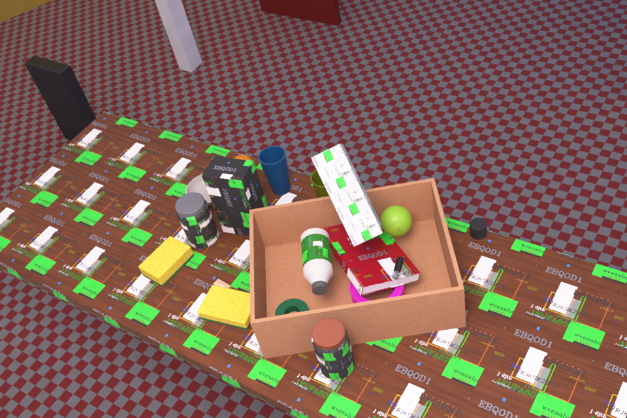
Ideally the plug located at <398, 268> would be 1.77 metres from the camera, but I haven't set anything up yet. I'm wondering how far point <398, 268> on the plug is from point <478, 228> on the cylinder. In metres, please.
0.23
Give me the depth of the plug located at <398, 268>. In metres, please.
1.43
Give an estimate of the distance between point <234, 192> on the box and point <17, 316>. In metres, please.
1.45
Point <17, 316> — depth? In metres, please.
2.65
